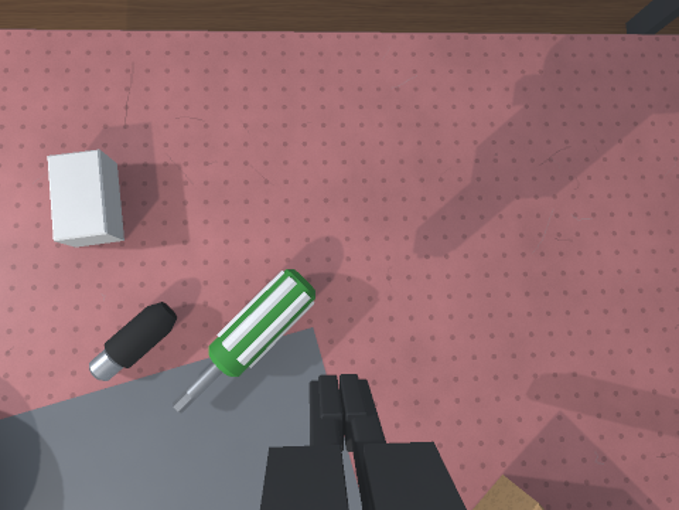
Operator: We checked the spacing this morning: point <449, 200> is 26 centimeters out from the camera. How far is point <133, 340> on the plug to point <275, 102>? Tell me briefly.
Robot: I get 16.7 centimeters.
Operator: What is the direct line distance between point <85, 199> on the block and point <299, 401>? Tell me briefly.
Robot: It comes to 16.6 centimeters.
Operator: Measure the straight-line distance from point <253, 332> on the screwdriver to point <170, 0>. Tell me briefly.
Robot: It comes to 136.2 centimeters.
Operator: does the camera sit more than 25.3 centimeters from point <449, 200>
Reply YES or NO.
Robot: YES.
